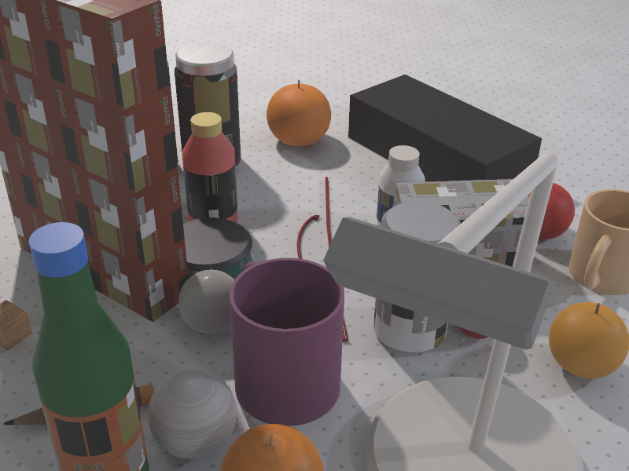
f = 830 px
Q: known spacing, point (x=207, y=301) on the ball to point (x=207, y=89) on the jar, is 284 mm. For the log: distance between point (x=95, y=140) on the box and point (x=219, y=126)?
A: Taking depth into account, point (x=95, y=140) on the box and point (x=219, y=126) are 172 mm apart.
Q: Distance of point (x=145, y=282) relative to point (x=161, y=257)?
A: The straight-line distance between point (x=161, y=257) and point (x=145, y=282) is 26 mm.
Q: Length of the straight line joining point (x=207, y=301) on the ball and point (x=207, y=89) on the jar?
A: The direct distance between point (x=207, y=301) on the ball and point (x=207, y=89) on the jar works out to 284 mm.
